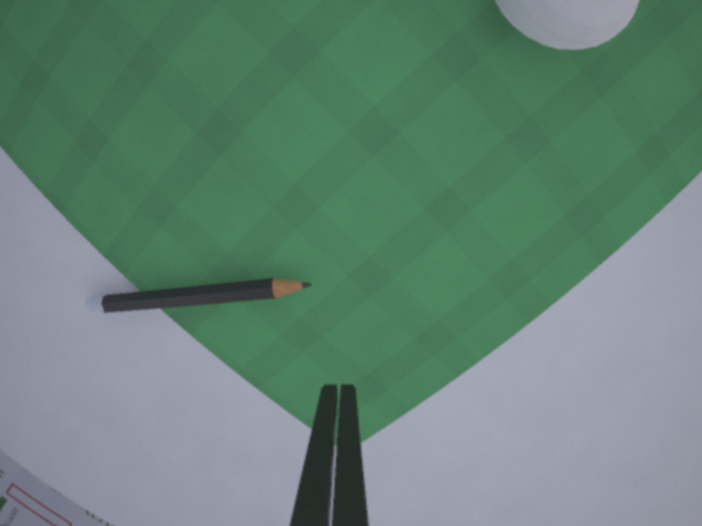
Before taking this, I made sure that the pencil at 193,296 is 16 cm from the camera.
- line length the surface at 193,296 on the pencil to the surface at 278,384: 5 cm
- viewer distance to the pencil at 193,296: 16 cm
